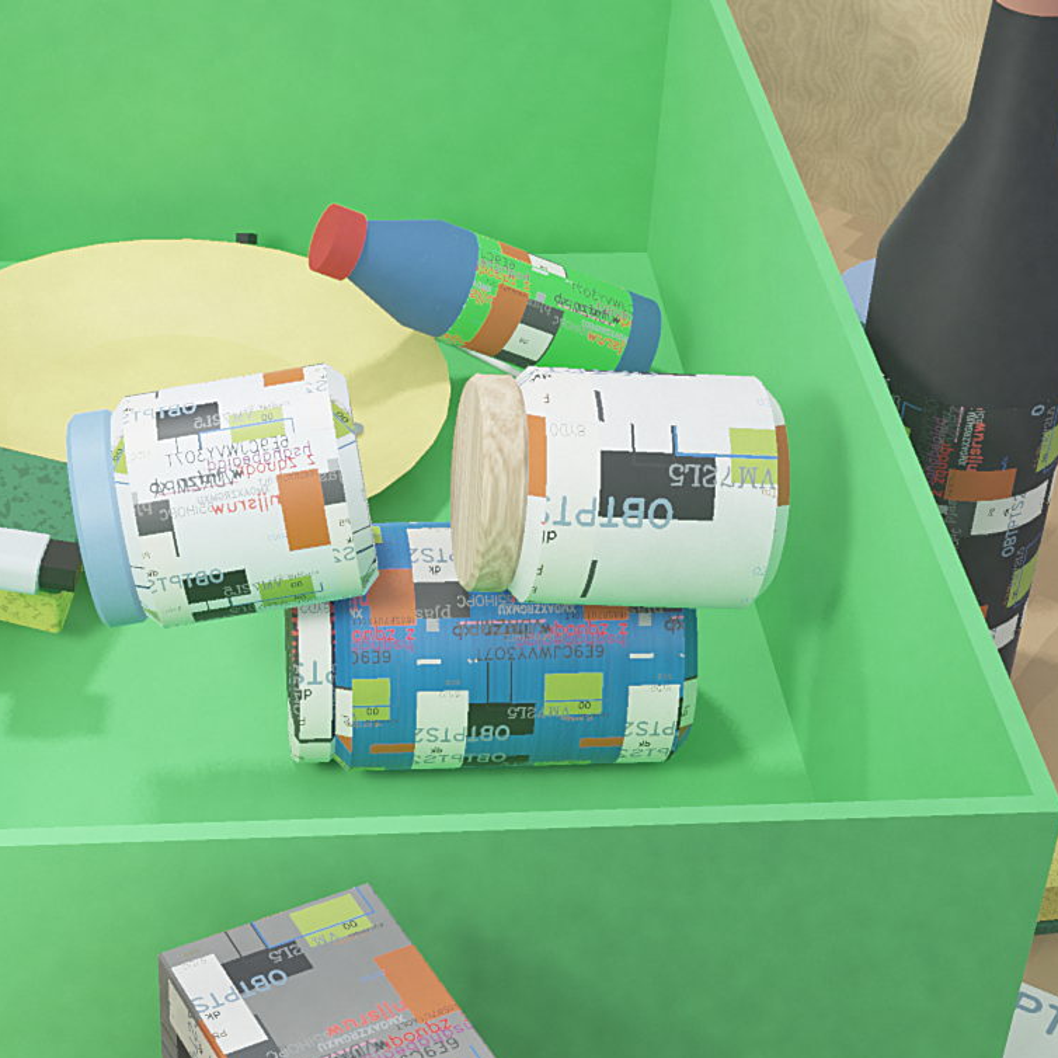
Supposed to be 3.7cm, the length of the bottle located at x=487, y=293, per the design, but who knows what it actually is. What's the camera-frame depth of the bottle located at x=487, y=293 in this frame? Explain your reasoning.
Real size ≈ 15.8 cm
Opposite edges: (315, 233), (653, 358)
Size in pixels = √((653 - 315)² + (358 - 233)²) = 360 px
Focal length ≈ 2590 px
Distance from the camera = focal length · real size / size in pixels = 2590 · 15.8 / 360 = 113.7 cm
